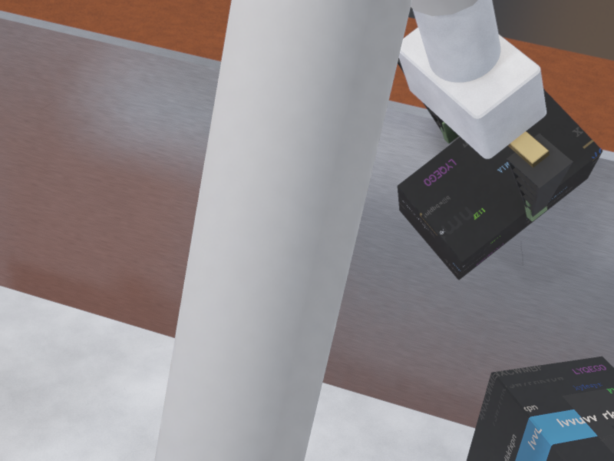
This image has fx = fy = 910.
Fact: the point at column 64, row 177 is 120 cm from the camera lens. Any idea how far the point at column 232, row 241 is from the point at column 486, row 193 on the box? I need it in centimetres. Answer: 55.7 cm
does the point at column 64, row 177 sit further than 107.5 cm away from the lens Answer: yes
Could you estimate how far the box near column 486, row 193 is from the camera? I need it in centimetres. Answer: 87.6 cm
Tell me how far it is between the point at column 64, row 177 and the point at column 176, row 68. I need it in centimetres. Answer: 23.8 cm
